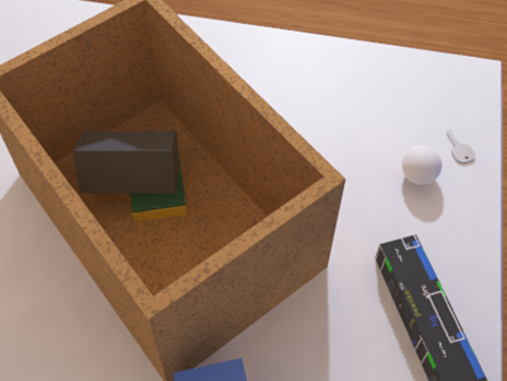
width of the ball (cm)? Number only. 4.2
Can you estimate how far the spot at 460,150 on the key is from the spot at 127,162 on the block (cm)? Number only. 37.9
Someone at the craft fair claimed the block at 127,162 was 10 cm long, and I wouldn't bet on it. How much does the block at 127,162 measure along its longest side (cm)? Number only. 10.6
